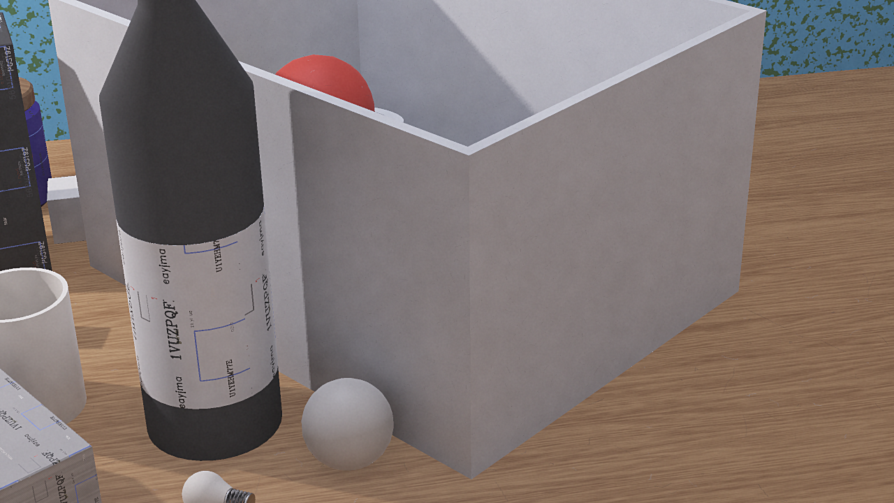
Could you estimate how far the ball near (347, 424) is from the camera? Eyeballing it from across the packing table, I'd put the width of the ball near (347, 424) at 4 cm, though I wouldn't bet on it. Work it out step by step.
True span: about 5.5 cm
Endpoints: (302, 424), (392, 424)
Apparent span = 392 - 302 = 90 px
Focal length: about 1420 px
Depth = focal length * true span / apparent span = 1420 * 5.5 / 90 = 86.8 cm
